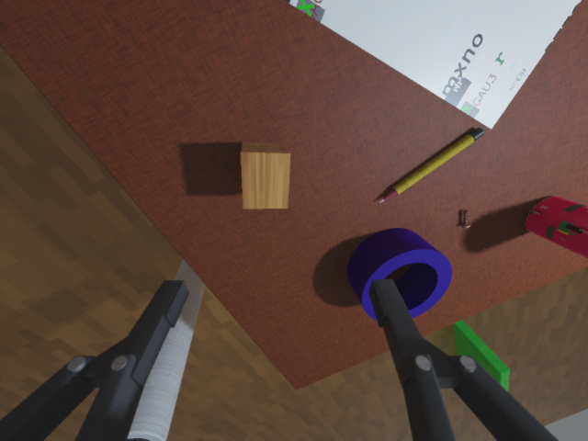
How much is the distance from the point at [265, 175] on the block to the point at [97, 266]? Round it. 47 inches
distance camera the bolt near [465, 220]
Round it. 12 inches
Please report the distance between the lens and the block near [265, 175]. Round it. 7 inches
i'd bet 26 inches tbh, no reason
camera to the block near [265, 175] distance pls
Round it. 7 inches
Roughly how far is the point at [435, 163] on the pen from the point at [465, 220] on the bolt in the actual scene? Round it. 4 inches
